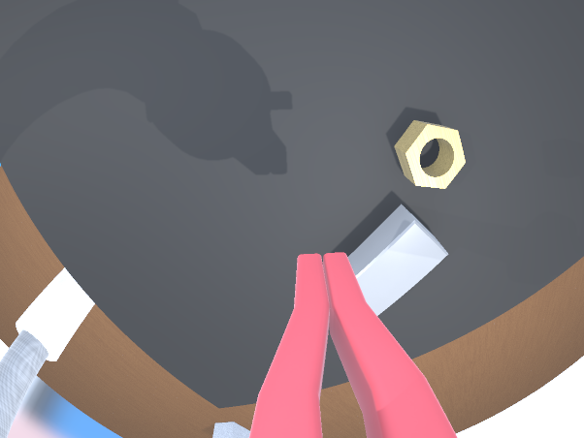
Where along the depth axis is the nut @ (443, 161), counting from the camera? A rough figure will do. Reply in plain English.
The depth at the nut @ (443, 161) is 16 centimetres.
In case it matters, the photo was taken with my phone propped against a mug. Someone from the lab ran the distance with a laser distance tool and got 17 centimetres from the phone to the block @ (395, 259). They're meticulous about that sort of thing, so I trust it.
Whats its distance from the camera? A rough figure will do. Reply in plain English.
The distance between the lens and the block @ (395, 259) is 17 centimetres.
